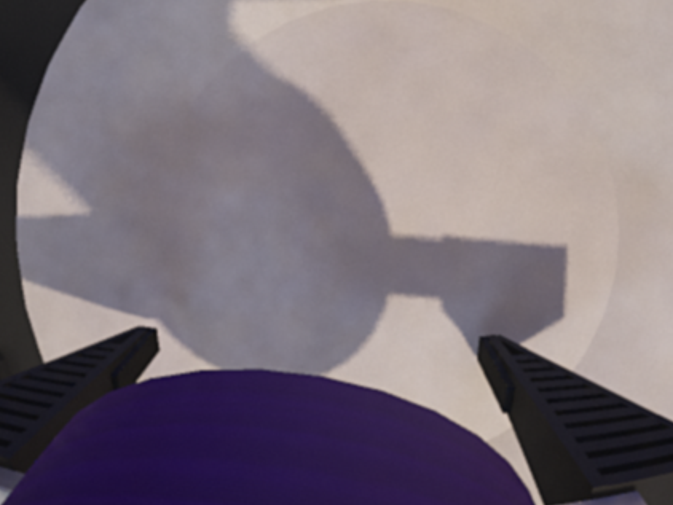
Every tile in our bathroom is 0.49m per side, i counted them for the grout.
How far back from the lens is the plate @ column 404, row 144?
0.147m
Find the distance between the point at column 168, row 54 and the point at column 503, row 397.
0.148m
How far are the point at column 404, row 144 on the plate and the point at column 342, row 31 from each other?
0.042m
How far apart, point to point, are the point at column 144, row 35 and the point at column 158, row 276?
0.084m
